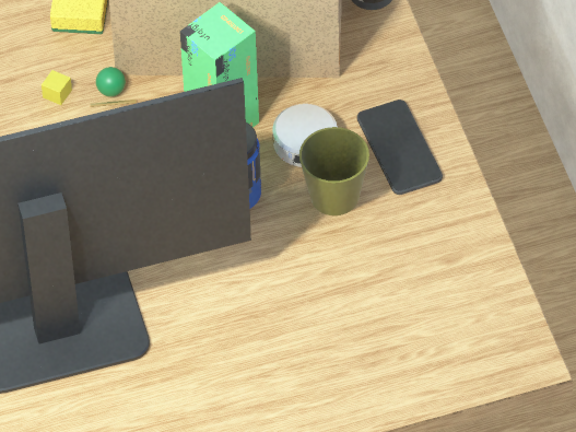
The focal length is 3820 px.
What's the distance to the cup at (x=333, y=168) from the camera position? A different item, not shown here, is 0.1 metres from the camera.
5 metres
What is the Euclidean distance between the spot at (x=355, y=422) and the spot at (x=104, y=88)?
0.6 metres
